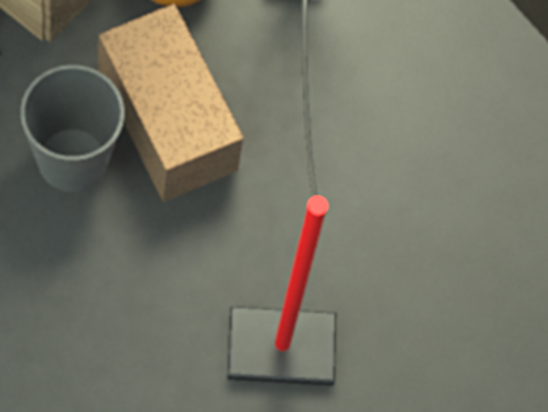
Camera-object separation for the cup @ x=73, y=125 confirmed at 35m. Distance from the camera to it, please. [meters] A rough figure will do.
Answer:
35m can't be right. It looks like about 2.2m.
